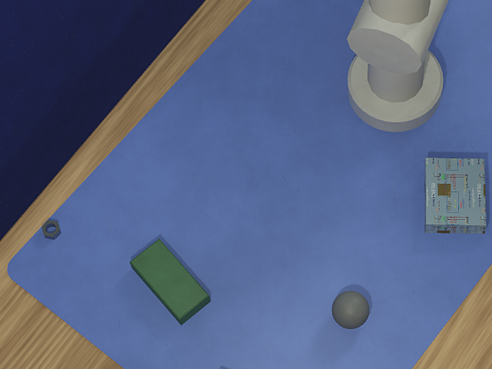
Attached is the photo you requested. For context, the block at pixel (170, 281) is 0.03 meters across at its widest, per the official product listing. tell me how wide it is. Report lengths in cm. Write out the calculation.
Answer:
Physical size = 3.0 cm (given)
No estimate is needed, so the answer is 3.0 cm.
